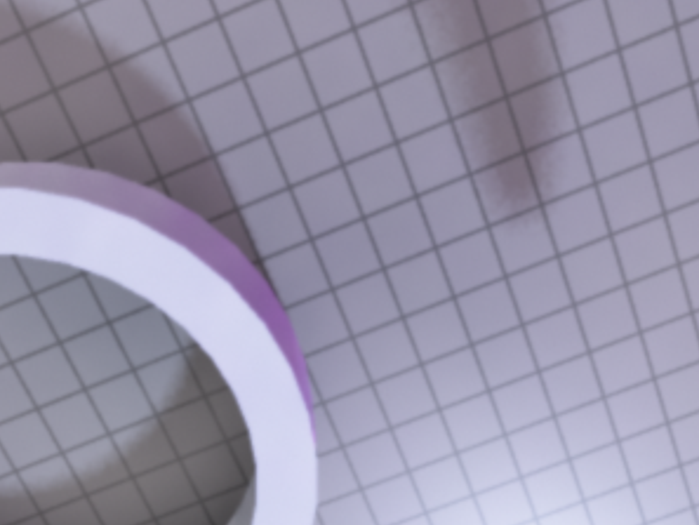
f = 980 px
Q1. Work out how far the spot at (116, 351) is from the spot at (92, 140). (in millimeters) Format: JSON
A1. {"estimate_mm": 37}

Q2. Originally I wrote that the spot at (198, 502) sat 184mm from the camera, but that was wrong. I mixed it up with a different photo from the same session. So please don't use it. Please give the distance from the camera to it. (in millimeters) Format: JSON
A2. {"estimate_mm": 182}

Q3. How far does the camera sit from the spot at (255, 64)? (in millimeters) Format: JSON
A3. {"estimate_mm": 163}

